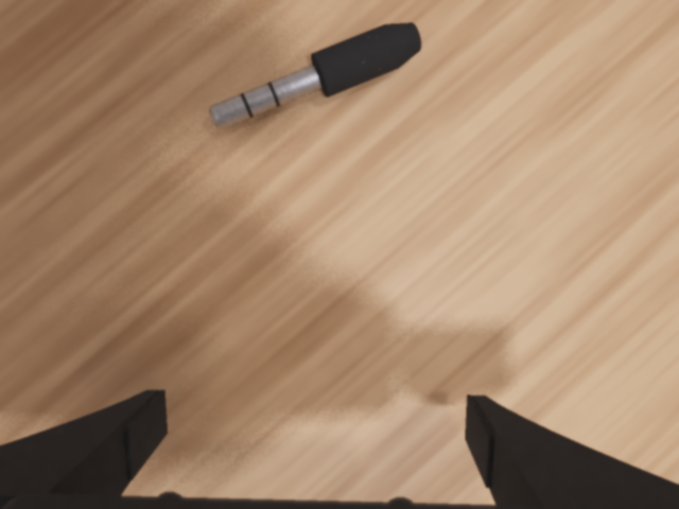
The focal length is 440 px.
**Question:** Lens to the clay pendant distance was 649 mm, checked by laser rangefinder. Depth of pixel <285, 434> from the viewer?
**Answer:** 125 mm

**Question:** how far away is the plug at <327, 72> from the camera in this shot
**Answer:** 111 mm

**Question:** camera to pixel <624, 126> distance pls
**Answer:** 130 mm

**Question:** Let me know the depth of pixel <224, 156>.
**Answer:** 121 mm

